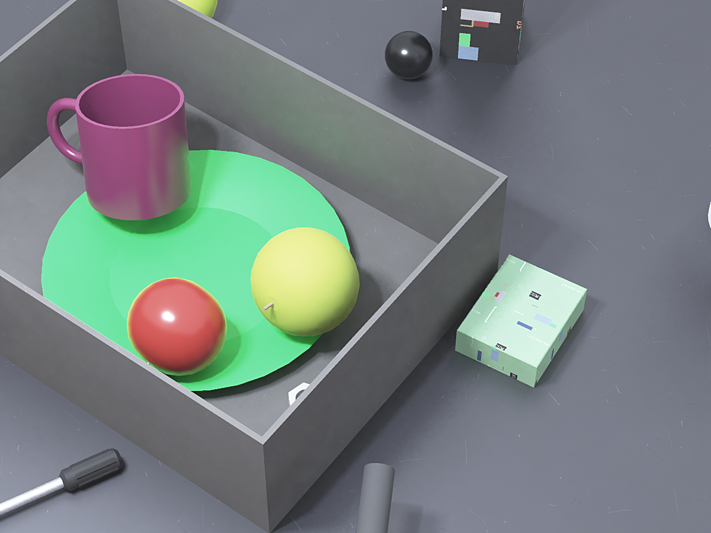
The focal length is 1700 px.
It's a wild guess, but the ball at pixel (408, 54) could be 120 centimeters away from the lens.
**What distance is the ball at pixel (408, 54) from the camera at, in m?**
approximately 1.5 m

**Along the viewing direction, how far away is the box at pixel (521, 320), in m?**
approximately 1.32 m

